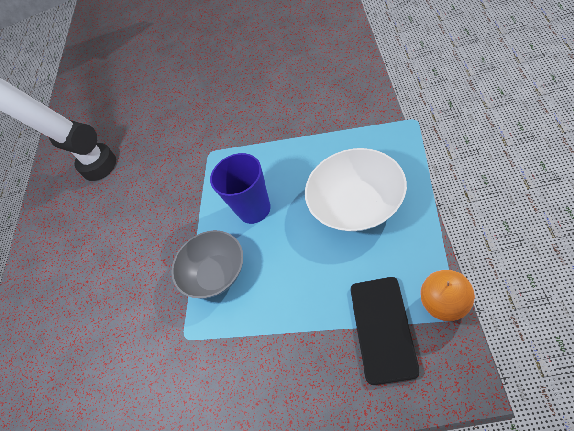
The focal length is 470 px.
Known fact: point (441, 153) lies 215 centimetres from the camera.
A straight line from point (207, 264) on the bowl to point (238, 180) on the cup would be 16 centimetres long.
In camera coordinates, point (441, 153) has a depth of 215 centimetres.
